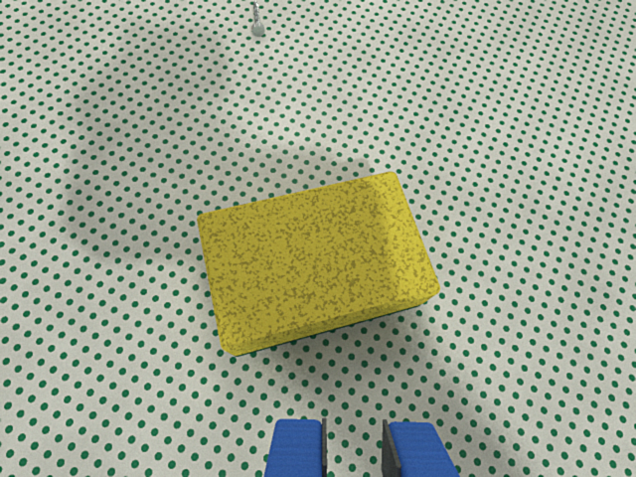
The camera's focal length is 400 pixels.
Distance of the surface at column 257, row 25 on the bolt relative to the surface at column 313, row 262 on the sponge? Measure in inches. ~7.7 inches
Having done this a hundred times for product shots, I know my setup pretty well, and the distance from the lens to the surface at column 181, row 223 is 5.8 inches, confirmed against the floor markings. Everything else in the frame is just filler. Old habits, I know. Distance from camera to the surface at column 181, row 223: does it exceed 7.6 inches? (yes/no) no
